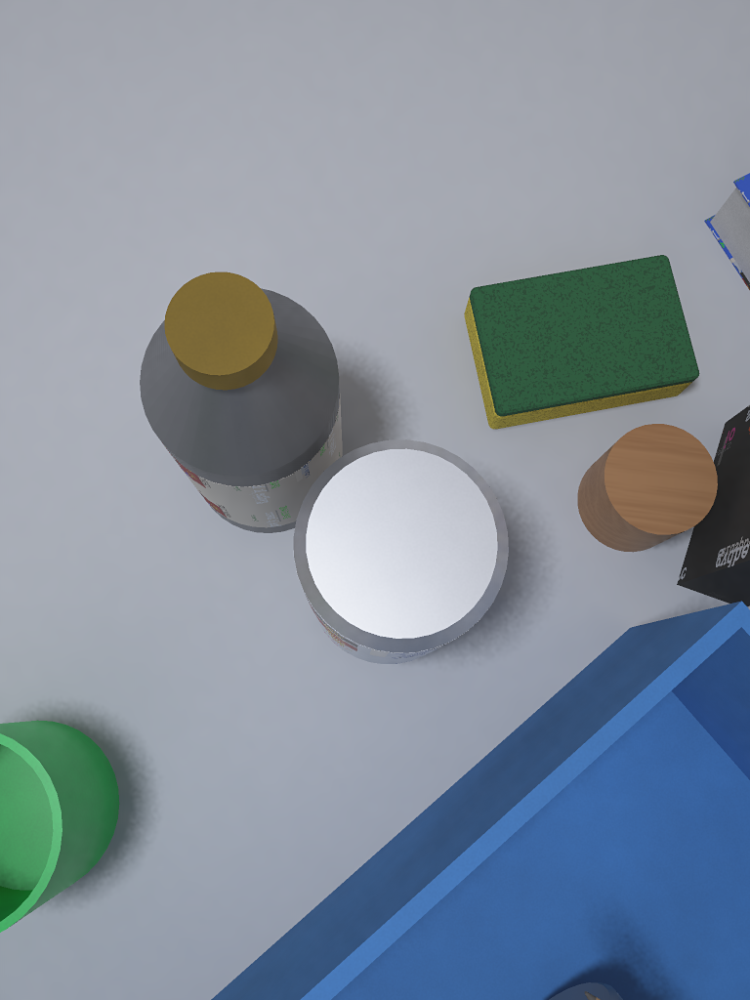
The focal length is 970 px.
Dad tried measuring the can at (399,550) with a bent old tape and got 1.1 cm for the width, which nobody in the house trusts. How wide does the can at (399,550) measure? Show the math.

Depth ≈ 29.4 cm
Edge pixels: (305, 594), (496, 499)
Size in pixels = √((496 − 305)² + (594 − 499)²) = 213 px
Physical size = depth × size in pixels / focal length = 29.4 × 213 / 970 = 6.5 cm
